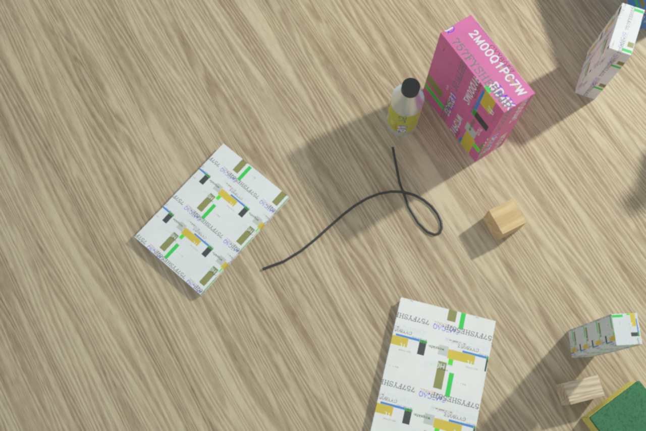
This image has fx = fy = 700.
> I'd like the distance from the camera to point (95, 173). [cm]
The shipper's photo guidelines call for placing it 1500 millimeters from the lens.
124.1 cm
